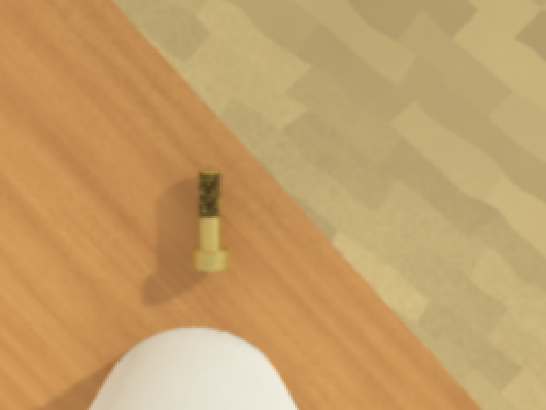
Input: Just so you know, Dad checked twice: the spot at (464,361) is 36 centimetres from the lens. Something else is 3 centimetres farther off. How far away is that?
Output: 39 centimetres
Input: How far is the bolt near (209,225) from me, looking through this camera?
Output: approximately 34 centimetres
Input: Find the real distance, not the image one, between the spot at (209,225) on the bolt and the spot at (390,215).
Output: approximately 5.3 centimetres
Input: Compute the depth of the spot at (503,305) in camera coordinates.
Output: approximately 35.8 centimetres
